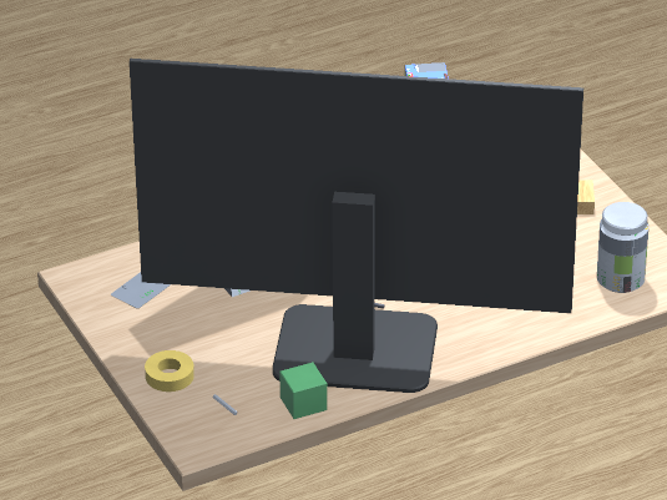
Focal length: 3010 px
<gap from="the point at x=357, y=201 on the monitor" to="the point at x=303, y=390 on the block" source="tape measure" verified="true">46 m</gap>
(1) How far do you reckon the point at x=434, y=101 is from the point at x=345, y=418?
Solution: 0.5 m
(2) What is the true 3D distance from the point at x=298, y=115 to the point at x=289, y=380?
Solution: 0.4 m
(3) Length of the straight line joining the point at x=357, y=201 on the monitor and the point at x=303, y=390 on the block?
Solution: About 0.3 m, going by the photo. Is 46 m a typo?
